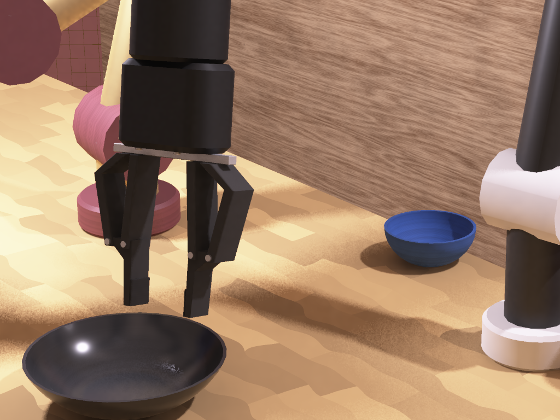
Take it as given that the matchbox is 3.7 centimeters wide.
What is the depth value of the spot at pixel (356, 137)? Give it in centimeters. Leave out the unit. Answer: 242.1
